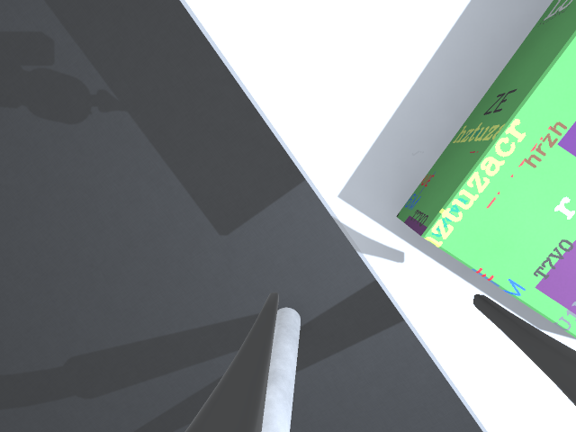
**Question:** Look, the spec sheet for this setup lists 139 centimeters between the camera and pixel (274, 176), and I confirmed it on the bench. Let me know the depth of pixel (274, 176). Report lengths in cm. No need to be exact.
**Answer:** 139 centimeters

